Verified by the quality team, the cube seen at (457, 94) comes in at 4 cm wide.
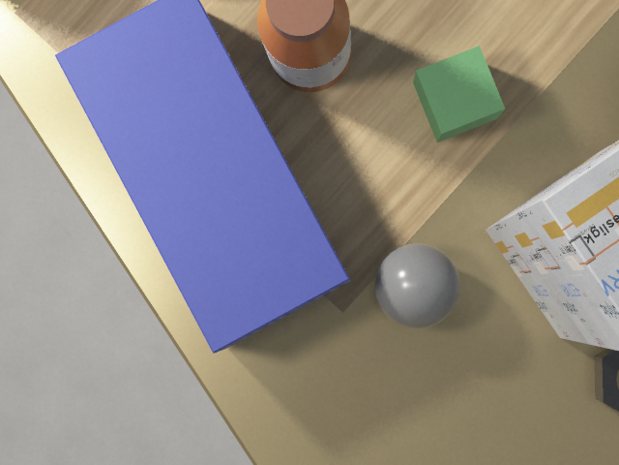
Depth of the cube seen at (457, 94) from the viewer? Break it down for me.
True span = 4.0 cm, as given
Endpoints: (423, 108), (493, 80)
Apparent span = sqrt((493 - 423)**2 + (108 - 80)**2) = 75 px
Focal length ~ 1180 px
Depth = focal length * true span / apparent span = 1180 * 4.0 / 75 = 62.9 cm
